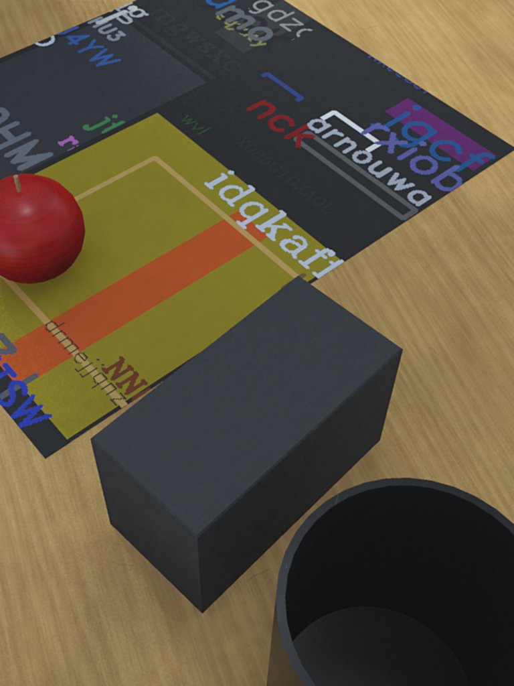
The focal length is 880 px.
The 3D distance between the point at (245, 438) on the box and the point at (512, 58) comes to 17.3 inches.
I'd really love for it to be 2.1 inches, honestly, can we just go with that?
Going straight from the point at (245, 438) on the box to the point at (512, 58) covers 17.3 inches.
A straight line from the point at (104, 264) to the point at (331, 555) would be 10 inches long.
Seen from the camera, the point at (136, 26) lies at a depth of 26.7 inches.
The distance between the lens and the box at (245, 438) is 14.2 inches.
